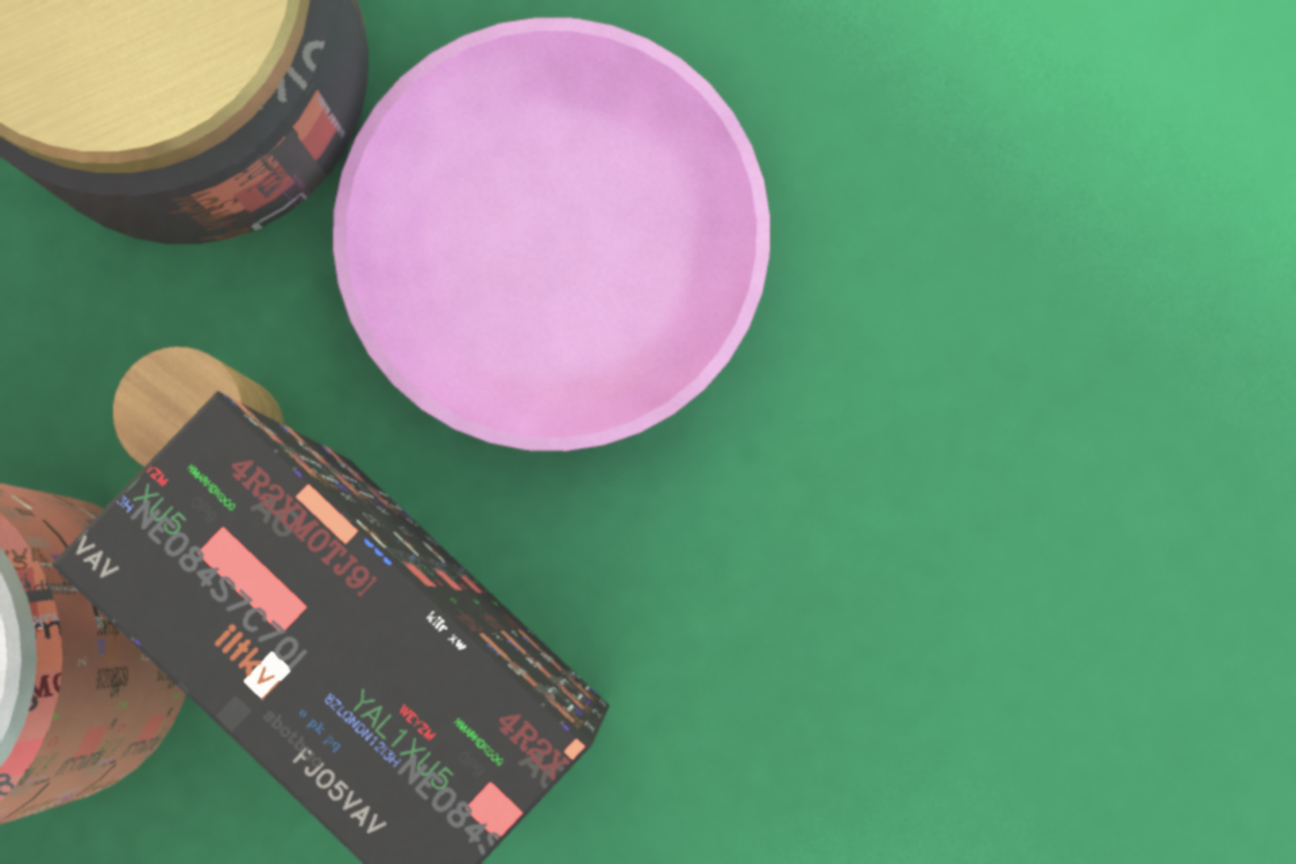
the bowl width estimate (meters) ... 0.1
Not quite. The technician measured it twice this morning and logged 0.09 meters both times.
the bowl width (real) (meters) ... 0.09
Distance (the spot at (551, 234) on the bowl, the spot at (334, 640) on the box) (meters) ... 0.18
